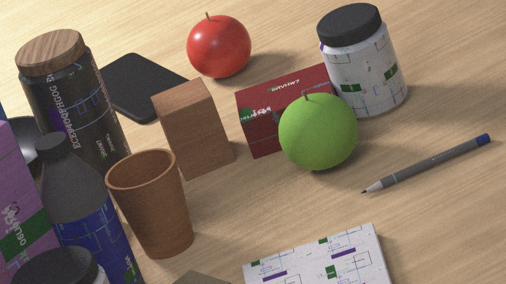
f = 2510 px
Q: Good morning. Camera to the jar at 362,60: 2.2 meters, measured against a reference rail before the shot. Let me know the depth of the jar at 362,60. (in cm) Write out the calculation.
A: Distance from the camera ≈ 220.0 cm (as stated)
So the depth is 220.0 cm.
